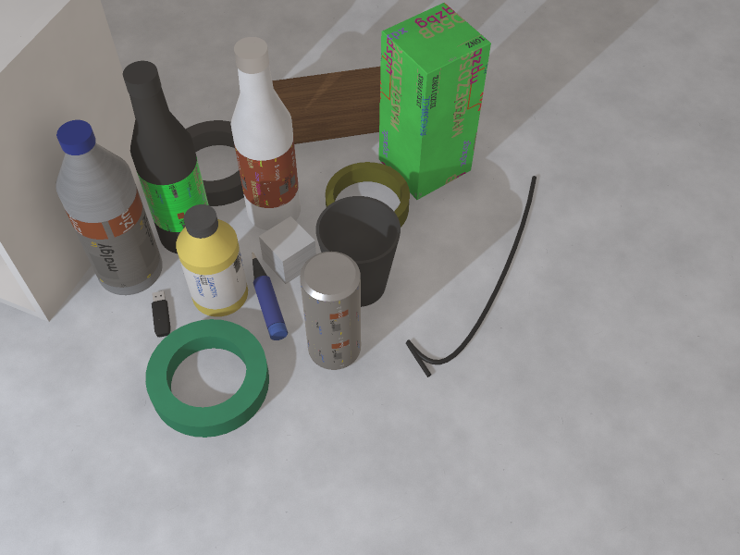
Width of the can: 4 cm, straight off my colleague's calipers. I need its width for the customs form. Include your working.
Actual size = 4.0 cm, as given
Answer: 4.0 cm
